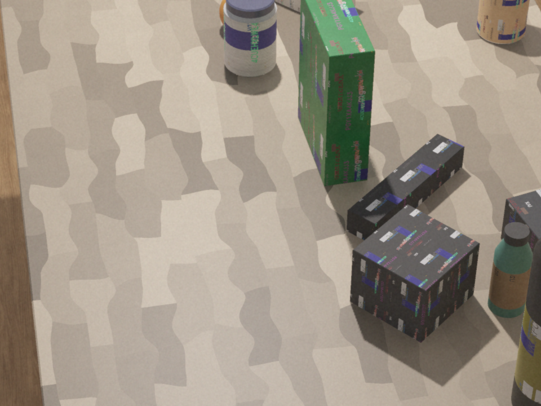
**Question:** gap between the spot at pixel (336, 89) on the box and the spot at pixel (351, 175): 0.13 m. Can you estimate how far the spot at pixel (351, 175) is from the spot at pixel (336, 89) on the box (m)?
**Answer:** 0.13 m

